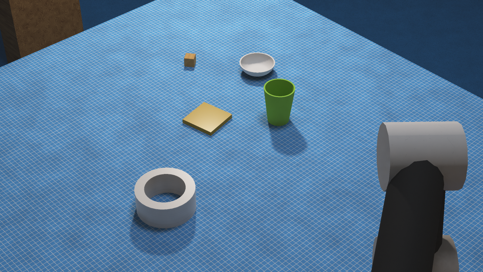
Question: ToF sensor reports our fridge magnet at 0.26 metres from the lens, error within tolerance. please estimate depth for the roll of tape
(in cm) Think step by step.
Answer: Actual span ≈ 10.8 cm
Edges: (135, 199), (195, 196)
Span in pixels = √((195 − 135)² + (199 − 196)²) = 60 px
Focal length ≈ 790 px
Depth = focal length × actual span ÷ span in pixels = 790 × 10.8 ÷ 60 = 142.2 cm
